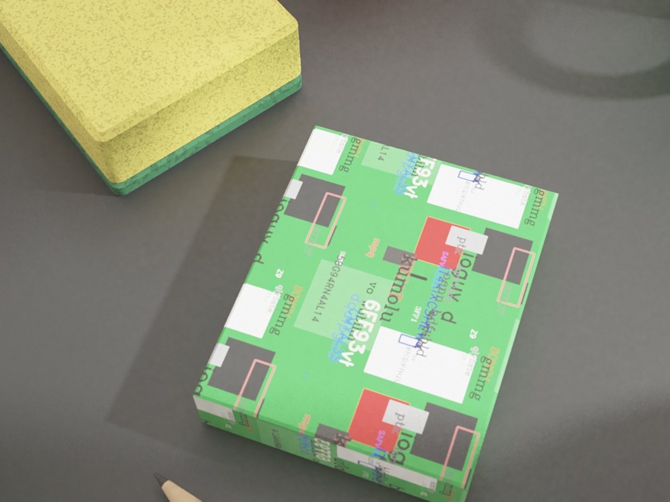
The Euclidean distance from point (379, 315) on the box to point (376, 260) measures 0.7 in.
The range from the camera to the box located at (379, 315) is 11.4 in.
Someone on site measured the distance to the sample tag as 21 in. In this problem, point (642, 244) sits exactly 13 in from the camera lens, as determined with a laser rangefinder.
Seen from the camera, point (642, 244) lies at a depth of 13 in.
